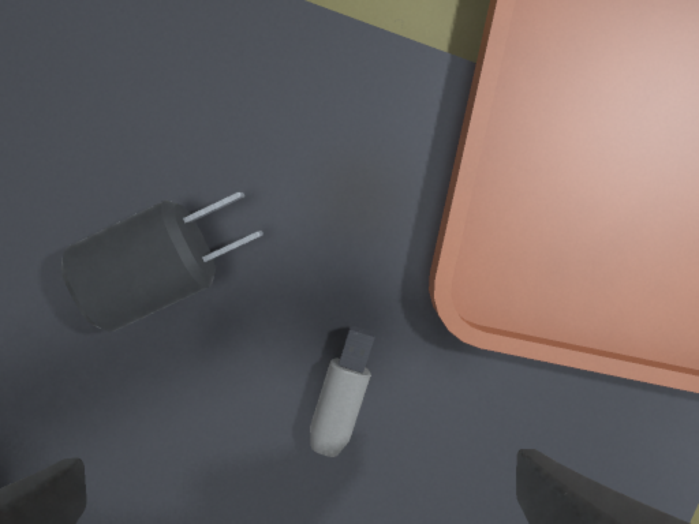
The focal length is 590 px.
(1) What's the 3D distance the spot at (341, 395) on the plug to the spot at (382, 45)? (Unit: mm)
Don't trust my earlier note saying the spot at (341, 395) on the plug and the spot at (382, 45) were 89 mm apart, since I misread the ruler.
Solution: 108 mm
